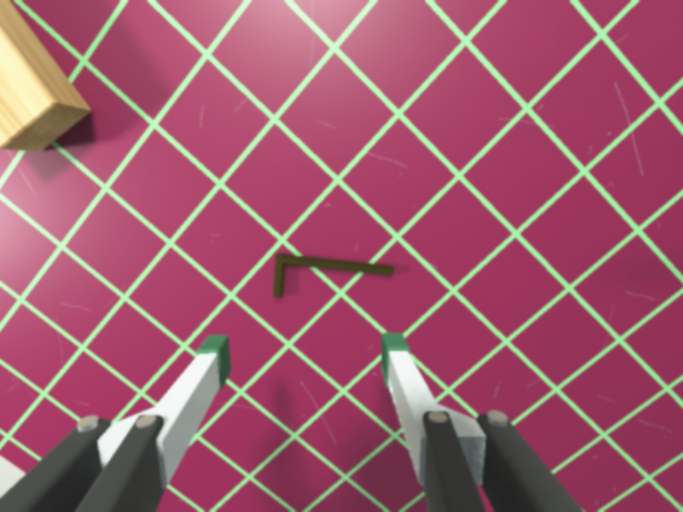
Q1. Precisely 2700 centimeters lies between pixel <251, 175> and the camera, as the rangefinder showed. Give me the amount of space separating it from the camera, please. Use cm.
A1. I think there's been a mix-up: it looks like 22.8 centimeters, not 2700 centimeters.

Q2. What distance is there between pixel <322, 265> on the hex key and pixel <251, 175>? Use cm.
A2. 7.3 centimeters

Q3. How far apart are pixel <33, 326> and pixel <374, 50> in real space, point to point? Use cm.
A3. 29.8 centimeters

